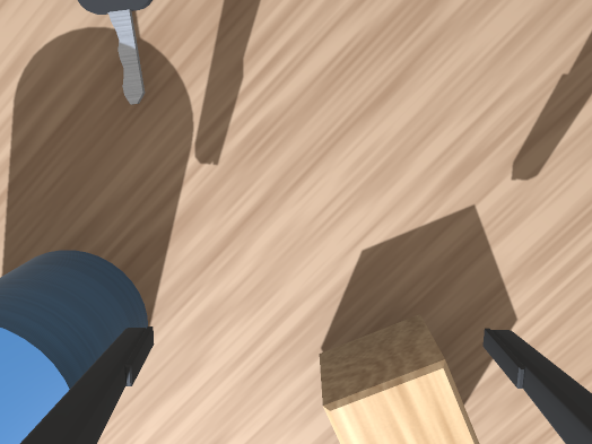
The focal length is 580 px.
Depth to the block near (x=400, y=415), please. 16.3cm.
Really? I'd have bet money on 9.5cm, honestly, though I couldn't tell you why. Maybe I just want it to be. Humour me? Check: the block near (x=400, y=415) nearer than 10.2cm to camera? No.
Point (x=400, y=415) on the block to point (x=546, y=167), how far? 9cm.
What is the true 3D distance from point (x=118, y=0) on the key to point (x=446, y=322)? 14.7cm.
